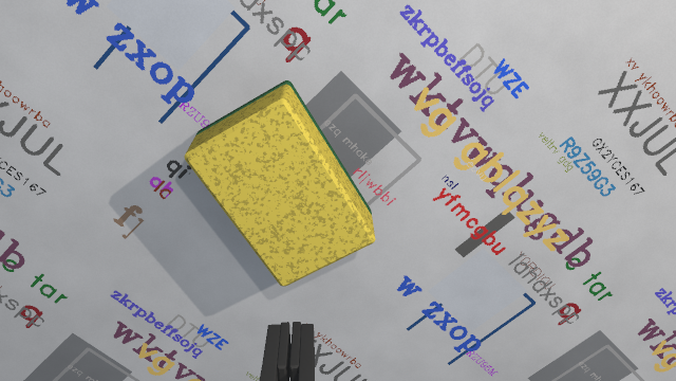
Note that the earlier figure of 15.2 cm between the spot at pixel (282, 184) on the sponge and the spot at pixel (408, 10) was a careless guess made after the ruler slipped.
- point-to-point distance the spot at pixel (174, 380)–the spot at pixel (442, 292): 17.9 cm
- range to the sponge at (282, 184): 27.8 cm
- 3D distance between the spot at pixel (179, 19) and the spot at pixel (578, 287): 26.7 cm
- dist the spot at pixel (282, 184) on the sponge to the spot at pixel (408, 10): 10.1 cm
